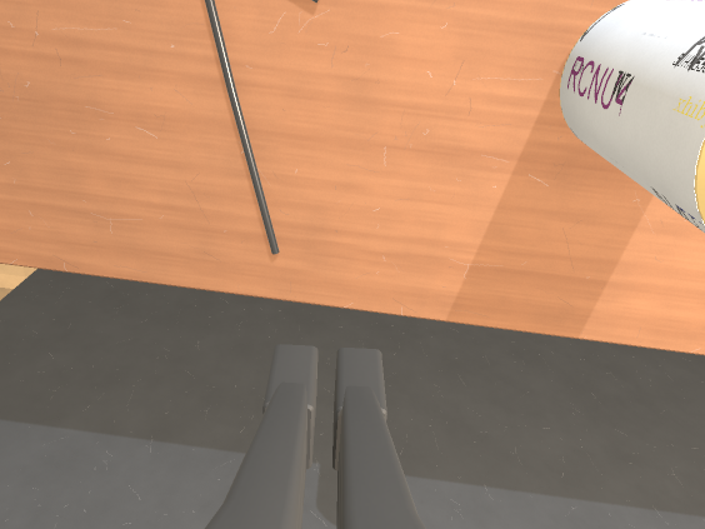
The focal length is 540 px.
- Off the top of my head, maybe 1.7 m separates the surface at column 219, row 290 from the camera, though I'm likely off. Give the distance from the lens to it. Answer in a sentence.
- The distance from the camera to the surface at column 219, row 290 is 0.302 m.
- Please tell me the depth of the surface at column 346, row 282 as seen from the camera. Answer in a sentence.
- The distance from the camera to the surface at column 346, row 282 is 0.297 m.
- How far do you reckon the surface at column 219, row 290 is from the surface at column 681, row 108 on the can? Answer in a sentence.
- Between the surface at column 681, row 108 on the can and the surface at column 219, row 290, the distance is 0.231 m.
